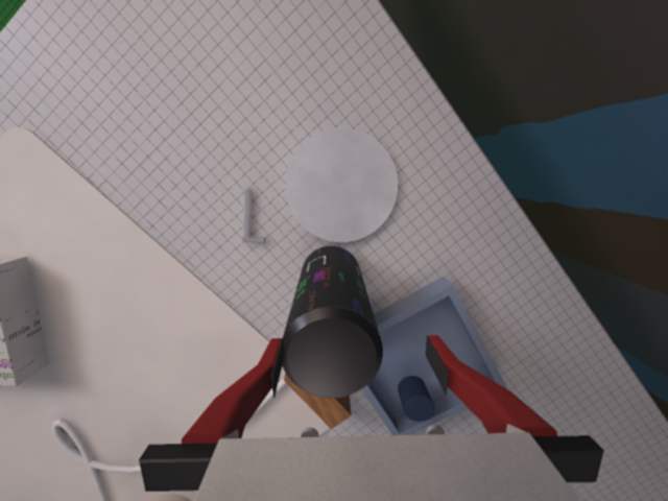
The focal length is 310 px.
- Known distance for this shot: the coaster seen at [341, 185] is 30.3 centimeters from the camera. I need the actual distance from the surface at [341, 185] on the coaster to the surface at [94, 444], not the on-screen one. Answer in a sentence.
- I get 43.1 centimeters.
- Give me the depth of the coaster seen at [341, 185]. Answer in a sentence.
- It's 30.3 centimeters, as stated.
